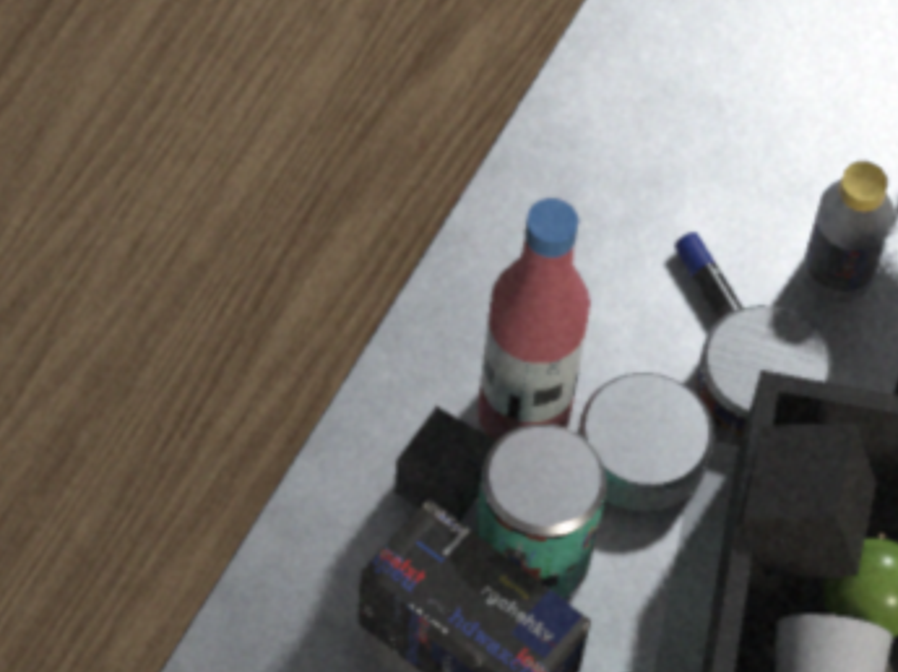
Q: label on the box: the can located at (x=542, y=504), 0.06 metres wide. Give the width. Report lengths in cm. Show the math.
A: True span = 6.0 cm (given)
Answer: 6.0 cm
